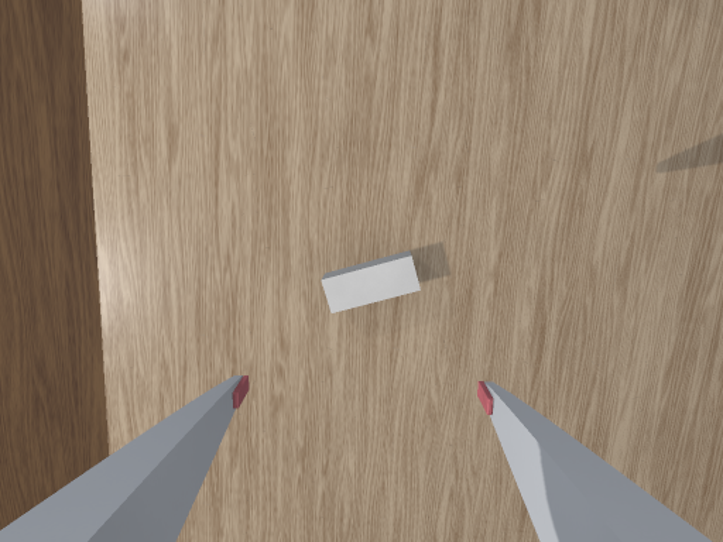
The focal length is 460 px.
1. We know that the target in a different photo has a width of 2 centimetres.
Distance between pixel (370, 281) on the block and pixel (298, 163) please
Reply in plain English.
~11.6 centimetres
